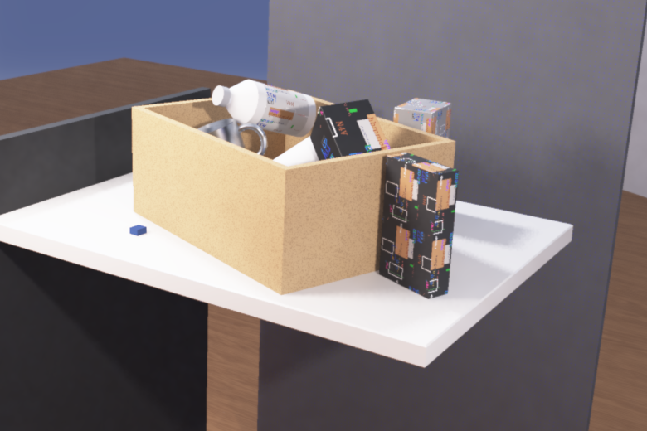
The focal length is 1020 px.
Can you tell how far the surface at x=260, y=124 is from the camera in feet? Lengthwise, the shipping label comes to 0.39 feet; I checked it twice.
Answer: 5 feet
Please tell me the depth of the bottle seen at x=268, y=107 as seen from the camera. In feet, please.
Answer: 5 feet
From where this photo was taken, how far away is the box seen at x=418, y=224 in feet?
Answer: 4 feet
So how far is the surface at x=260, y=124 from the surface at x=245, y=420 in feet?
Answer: 4 feet
